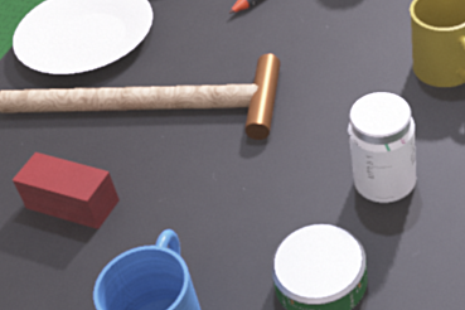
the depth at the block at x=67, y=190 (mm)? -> 874
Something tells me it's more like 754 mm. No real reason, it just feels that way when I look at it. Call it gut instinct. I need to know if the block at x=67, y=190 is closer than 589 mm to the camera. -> no
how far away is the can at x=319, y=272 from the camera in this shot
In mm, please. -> 790
